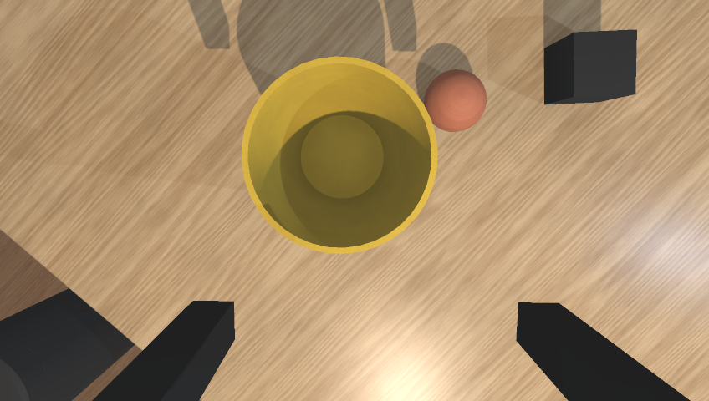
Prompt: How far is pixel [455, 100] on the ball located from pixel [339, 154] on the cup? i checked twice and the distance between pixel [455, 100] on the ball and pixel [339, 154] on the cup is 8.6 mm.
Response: Roughly 8.6 cm. The 8.6 mm figure must have the wrong number or unit.

